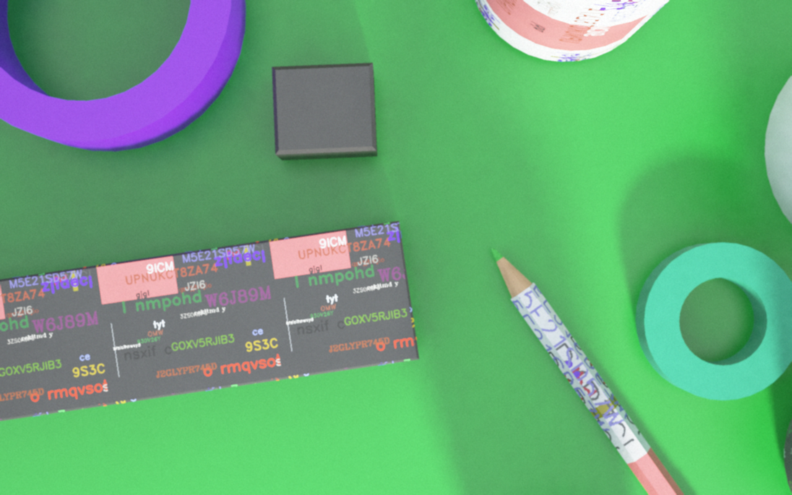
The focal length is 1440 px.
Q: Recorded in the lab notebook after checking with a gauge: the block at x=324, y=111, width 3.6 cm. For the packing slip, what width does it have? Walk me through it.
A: Real size ≈ 3.6 cm (from the question)
There's nothing to calculate: the width is 3.6 cm.
